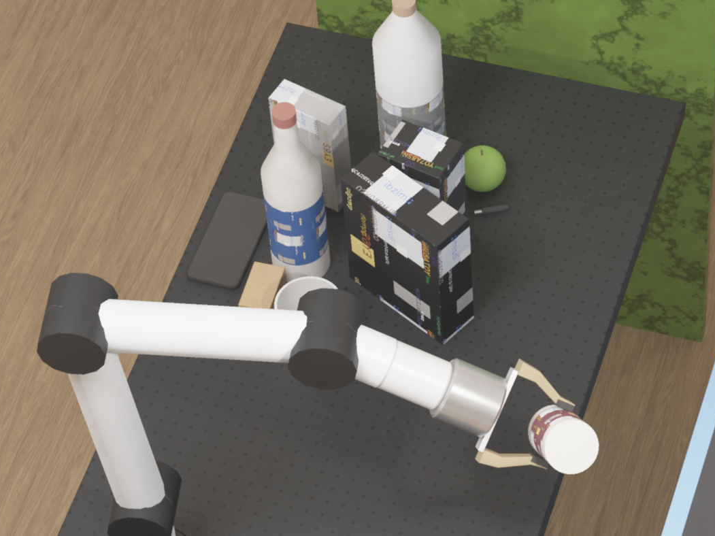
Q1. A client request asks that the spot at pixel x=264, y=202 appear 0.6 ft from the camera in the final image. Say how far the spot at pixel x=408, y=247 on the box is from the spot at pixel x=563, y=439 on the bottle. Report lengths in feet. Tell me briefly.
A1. Approximately 1.8 ft.

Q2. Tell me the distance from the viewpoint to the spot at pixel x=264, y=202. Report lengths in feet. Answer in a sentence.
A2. The depth is 12.9 ft.

